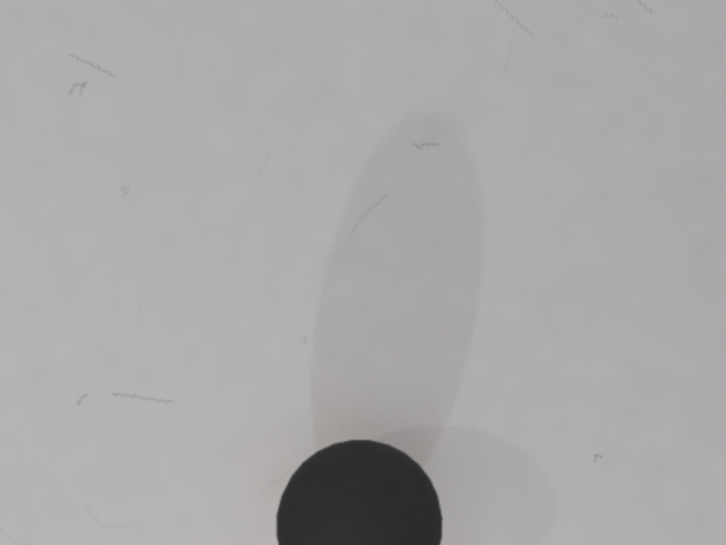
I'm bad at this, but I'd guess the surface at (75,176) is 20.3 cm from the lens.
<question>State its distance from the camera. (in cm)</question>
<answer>25.6 cm</answer>
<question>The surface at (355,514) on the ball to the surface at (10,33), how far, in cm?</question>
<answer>15.9 cm</answer>
